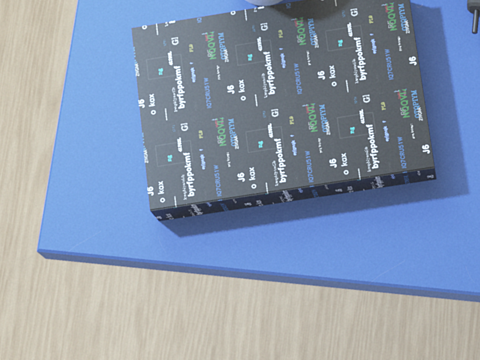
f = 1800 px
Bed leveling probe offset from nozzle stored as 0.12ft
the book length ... 0.7ft
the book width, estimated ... 0.5ft
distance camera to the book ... 4.3ft
